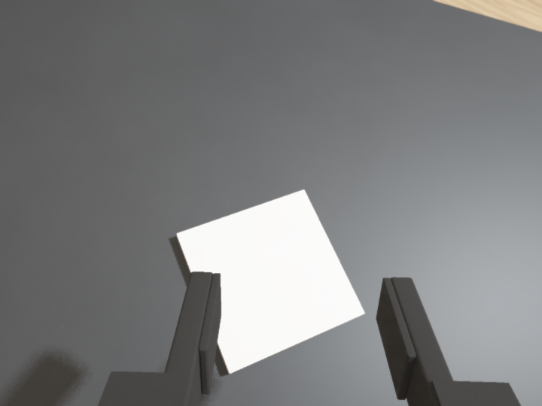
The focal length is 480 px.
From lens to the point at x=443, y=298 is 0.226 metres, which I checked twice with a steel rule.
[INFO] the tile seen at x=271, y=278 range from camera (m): 0.213
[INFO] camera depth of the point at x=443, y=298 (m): 0.226
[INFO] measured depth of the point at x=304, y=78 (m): 0.267
